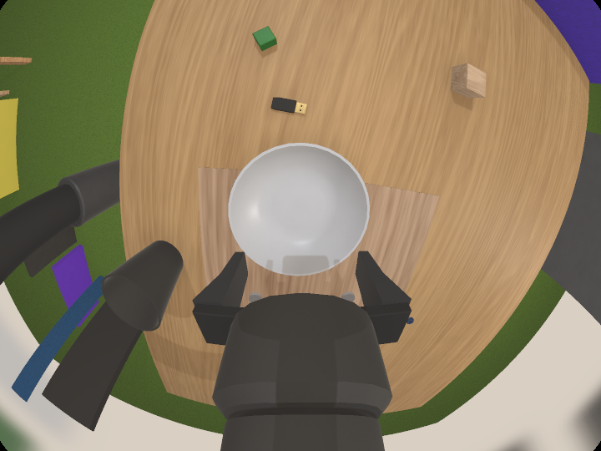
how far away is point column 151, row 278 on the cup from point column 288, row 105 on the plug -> approx. 25.3 centimetres
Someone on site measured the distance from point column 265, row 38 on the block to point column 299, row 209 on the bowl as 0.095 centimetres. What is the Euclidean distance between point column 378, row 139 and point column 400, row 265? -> approx. 19.3 centimetres
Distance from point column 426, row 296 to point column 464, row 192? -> approx. 19.7 centimetres
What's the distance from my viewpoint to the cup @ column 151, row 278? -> approx. 22.5 centimetres
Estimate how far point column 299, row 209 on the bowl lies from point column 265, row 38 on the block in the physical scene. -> That 0.095 centimetres doesn't fit this picture. I'd estimate 20.8 centimetres.
